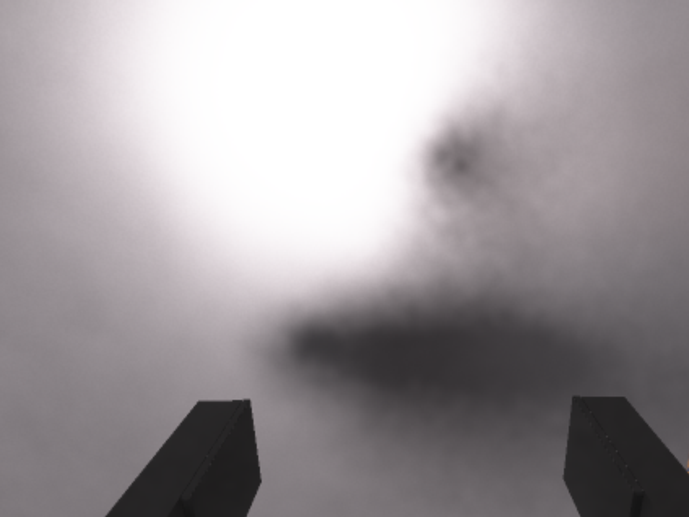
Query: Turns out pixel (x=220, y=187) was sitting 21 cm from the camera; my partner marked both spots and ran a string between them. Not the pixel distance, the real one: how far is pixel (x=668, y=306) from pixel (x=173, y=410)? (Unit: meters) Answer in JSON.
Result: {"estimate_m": 0.241}
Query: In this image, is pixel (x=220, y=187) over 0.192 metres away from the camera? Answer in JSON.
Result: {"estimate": true}
